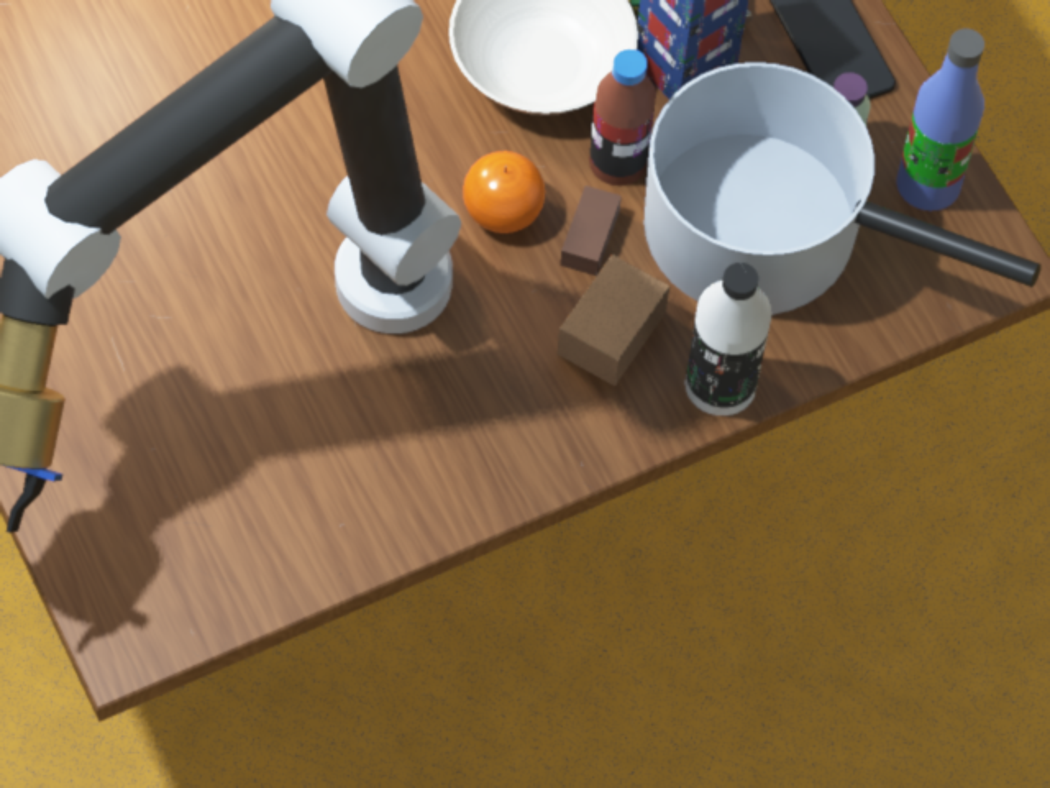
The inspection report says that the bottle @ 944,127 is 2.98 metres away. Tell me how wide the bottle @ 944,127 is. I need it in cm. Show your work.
Distance = 298.0 cm (given)
Opposite edges: (913, 110), (977, 128)
Span in the image = sqrt((977 - 913)**2 + (128 - 110)**2) = 66 px
Focal length ~ 3350 px
Physical span = distance * span in the image / focal length = 298.0 * 66 / 3350 = 5.9 cm
